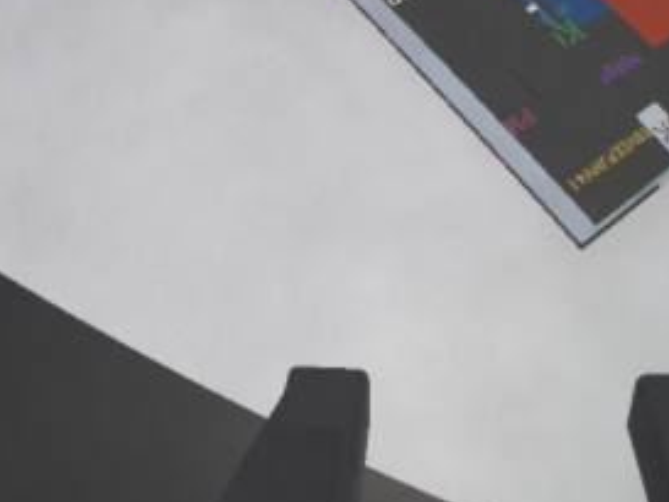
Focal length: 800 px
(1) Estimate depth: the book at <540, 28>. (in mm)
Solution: Its depth is about 322 millimetres.
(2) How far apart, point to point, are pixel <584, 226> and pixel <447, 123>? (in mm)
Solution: I'd say 75 millimetres.
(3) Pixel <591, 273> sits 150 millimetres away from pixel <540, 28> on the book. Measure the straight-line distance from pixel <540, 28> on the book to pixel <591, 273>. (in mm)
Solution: No need to estimate: it's 150 millimetres.
